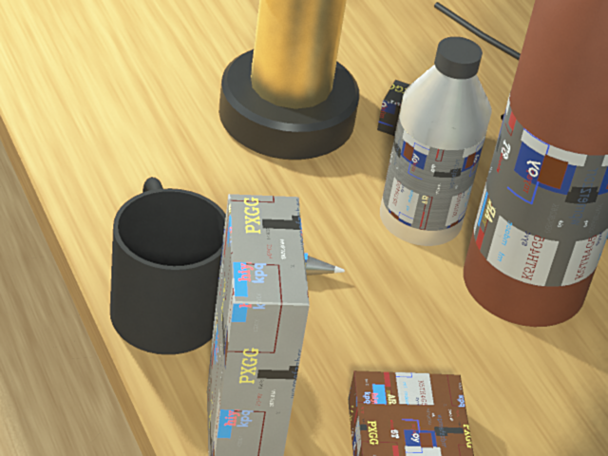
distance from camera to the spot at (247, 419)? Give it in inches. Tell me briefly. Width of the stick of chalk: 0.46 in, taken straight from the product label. Estimated at 32.2 in.
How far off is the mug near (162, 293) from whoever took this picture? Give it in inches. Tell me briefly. Roughly 35.7 in.
